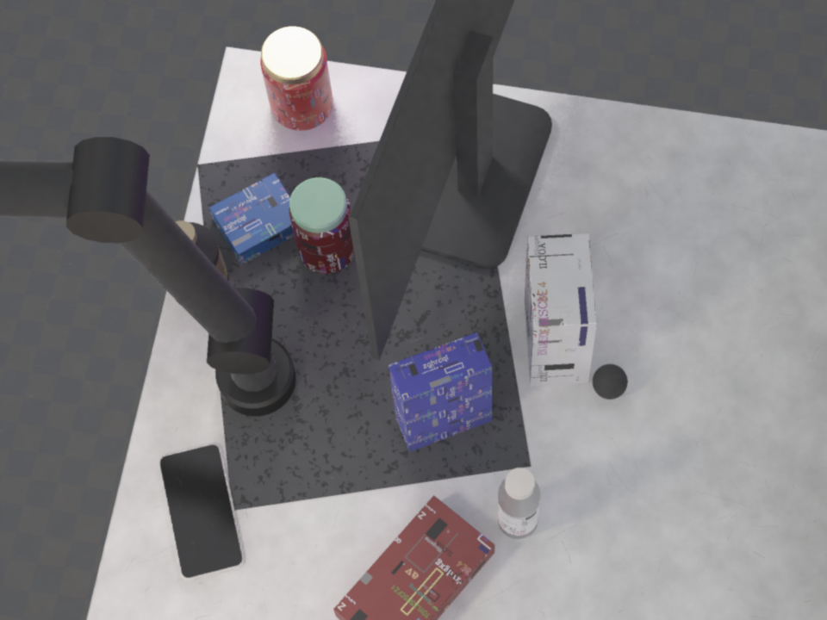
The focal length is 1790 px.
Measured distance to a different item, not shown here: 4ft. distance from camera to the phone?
~6.4ft
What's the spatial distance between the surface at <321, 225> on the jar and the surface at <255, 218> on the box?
~0.5ft
